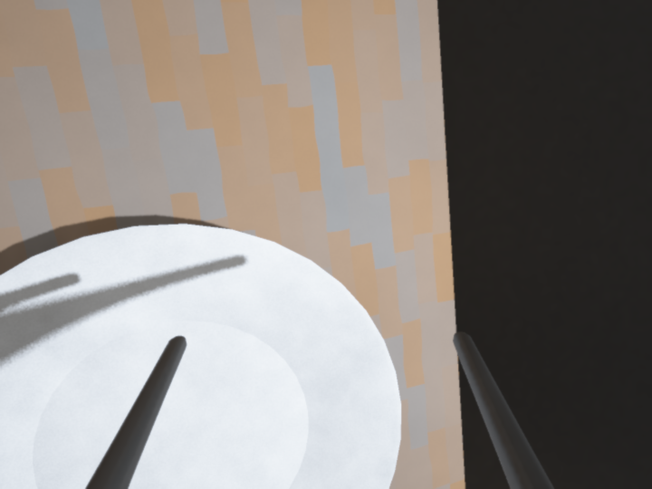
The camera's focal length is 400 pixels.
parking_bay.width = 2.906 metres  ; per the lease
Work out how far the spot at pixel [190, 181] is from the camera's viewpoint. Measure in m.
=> 0.191 metres
